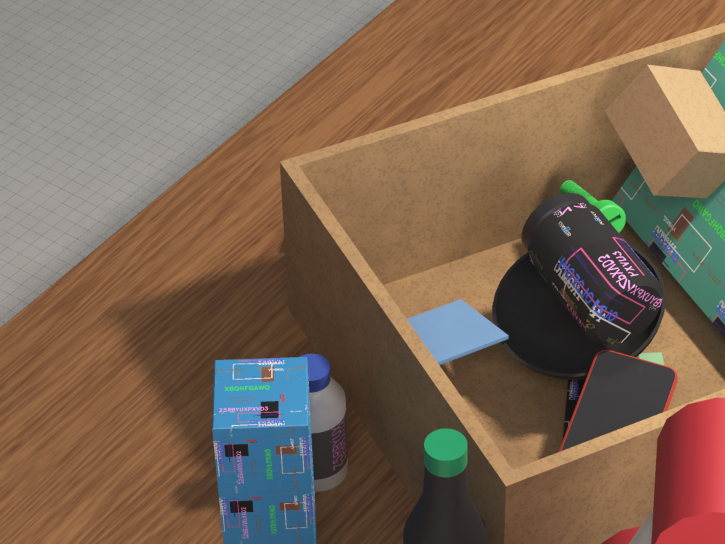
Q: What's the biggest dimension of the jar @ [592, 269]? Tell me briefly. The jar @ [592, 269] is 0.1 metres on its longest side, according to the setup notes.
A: The true length of the jar @ [592, 269], not its pixel size, is 0.1 metres.
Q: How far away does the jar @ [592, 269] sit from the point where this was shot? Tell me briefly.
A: Measured from the camera, the jar @ [592, 269] is 1.29 metres away.
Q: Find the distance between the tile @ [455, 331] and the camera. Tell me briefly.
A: The depth of the tile @ [455, 331] is 1.33 metres.
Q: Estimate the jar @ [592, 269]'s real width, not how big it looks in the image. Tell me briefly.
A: The width across the jar @ [592, 269] works out to 0.05 metres.
